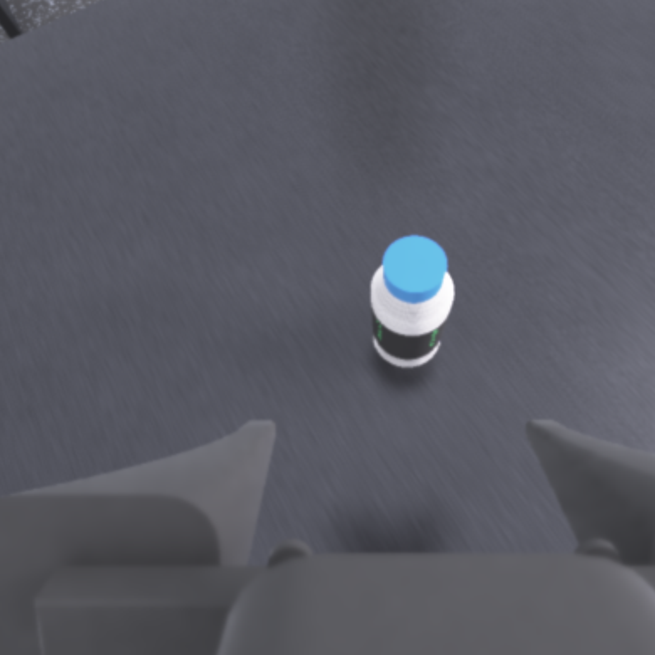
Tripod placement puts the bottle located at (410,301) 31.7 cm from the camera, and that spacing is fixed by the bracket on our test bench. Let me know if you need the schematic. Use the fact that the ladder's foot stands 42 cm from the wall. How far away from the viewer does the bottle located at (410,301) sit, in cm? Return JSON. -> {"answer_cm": 31.7}
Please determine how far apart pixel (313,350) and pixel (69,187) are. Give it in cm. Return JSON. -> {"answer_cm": 31.2}
